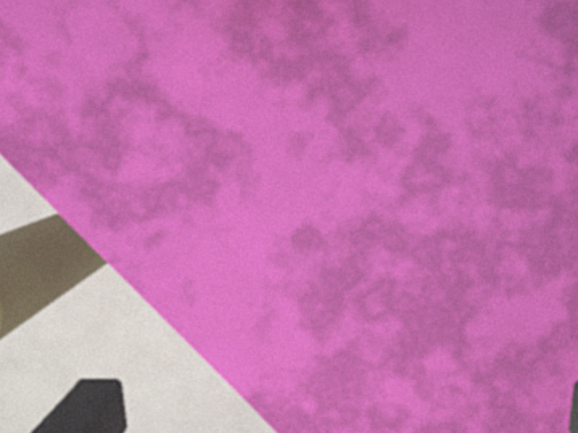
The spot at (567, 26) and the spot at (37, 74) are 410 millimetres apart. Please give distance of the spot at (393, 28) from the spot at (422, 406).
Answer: approximately 311 millimetres
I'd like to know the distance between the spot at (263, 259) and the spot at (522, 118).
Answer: approximately 236 millimetres
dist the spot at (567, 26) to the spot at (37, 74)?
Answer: 410 millimetres
